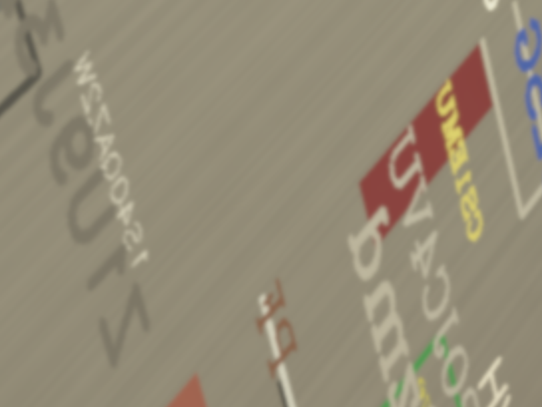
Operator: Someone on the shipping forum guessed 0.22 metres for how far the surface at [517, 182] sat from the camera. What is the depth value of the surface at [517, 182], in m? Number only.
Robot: 0.391
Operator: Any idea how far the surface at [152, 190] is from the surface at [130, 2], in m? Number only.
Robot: 0.02
